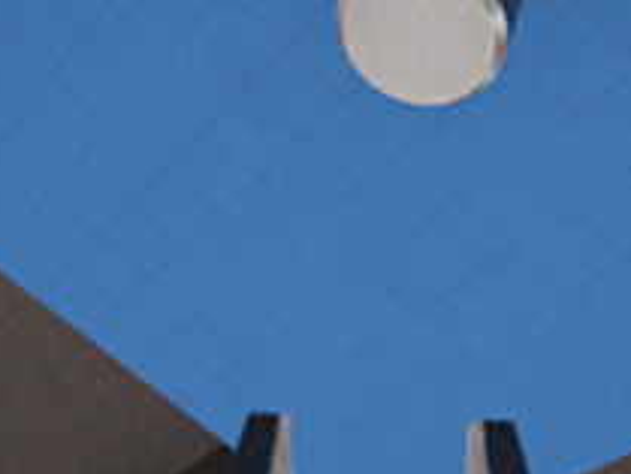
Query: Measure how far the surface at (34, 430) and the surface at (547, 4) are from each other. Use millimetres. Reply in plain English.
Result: approx 2095mm
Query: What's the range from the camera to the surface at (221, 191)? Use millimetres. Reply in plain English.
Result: The depth is 658mm.
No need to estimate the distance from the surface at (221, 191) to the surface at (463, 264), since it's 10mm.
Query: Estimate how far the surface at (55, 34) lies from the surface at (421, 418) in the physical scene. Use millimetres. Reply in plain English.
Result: I'd say 367mm.
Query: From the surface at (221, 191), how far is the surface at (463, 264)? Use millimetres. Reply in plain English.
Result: I think there's been a mix-up: it looks like 163mm, not 10mm.
